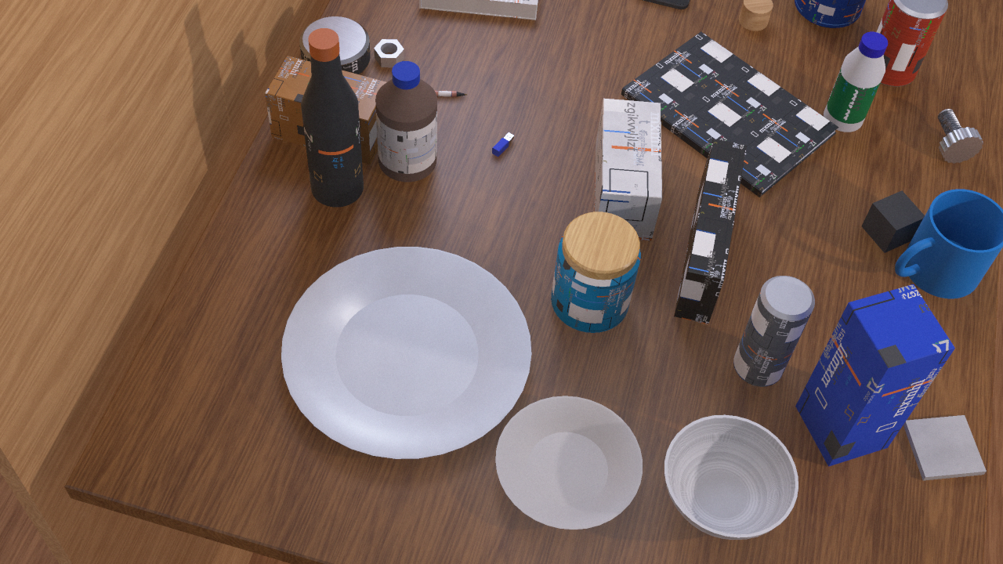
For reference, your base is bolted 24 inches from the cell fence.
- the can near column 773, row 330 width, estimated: 2 inches
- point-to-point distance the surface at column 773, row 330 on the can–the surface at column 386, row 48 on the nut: 24.7 inches
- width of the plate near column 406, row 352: 10.1 inches
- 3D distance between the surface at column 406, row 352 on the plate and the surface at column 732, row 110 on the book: 20.5 inches
